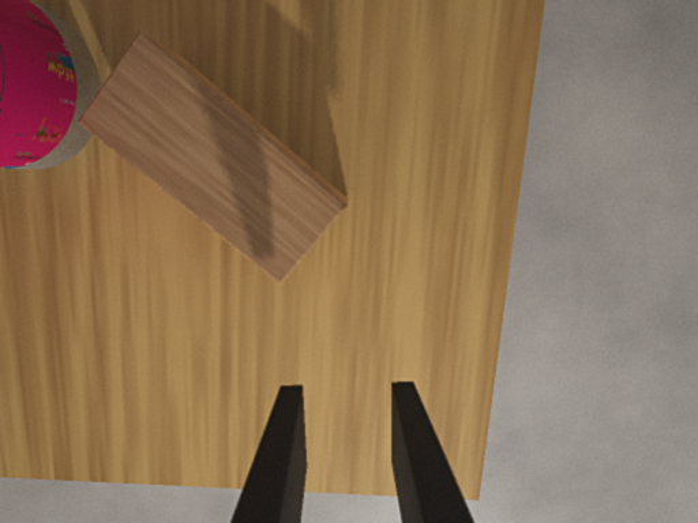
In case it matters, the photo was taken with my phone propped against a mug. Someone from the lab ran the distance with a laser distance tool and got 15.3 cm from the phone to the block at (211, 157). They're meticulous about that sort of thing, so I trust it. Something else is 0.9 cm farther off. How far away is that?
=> 16.2 cm.
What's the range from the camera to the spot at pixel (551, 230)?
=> 20.4 cm.
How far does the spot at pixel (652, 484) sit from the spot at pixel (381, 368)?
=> 16.4 cm.
